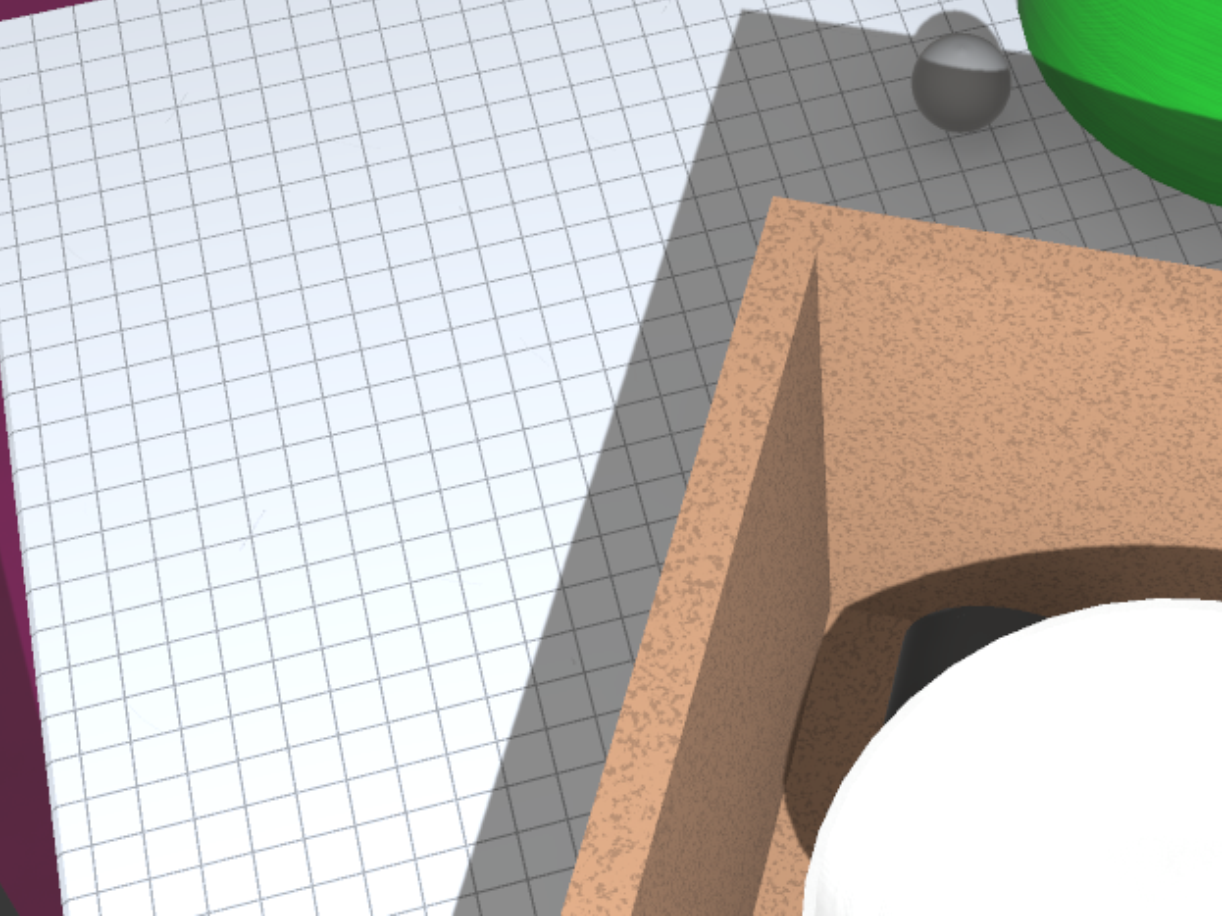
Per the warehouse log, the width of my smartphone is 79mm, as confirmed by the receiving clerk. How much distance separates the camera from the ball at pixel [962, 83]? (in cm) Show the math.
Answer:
Actual size ≈ 3.0 cm
Endpoints: (913, 83), (1011, 83)
Apparent size = 1011 − 913 = 98 px
Focal length ≈ 2840 px
Distance = focal length × actual size ÷ apparent size = 2840 × 3.0 ÷ 98 = 86.9 cm
